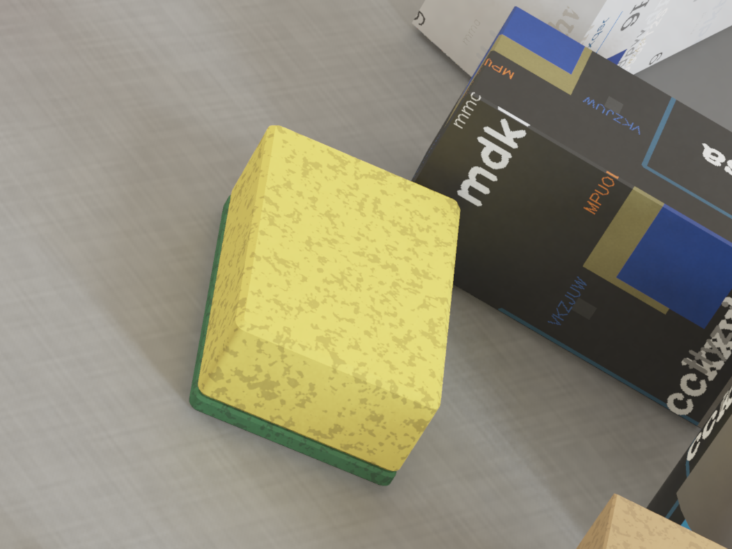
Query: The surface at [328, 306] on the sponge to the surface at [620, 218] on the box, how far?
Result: Somewhere around 0.12 m.
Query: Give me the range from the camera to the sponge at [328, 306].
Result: Depth: 1.27 m.
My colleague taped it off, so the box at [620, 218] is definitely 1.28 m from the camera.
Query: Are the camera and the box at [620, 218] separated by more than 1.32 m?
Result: No.
